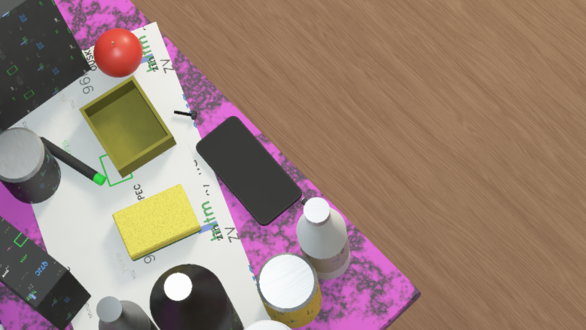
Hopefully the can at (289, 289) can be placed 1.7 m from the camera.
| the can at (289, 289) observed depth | 1.9 m |
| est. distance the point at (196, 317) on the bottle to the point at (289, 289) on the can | 0.2 m |
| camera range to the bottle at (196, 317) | 1.8 m |
